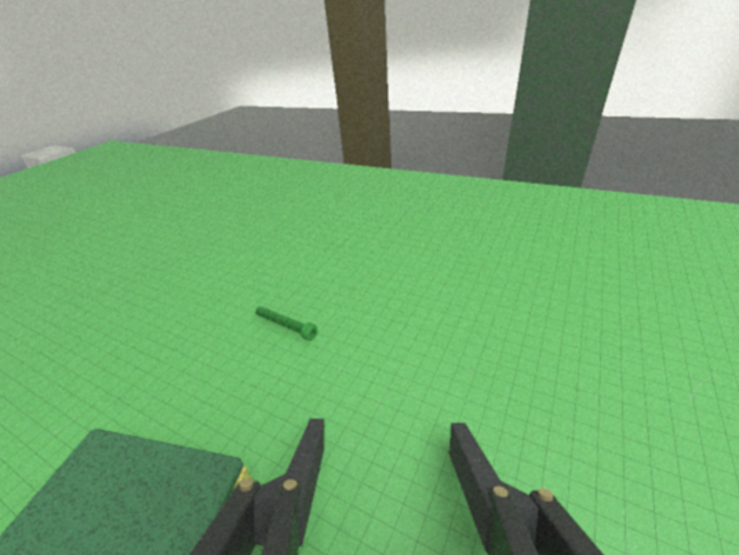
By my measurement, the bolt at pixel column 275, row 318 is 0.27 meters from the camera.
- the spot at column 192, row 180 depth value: 0.546 meters
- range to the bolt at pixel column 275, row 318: 0.27 meters
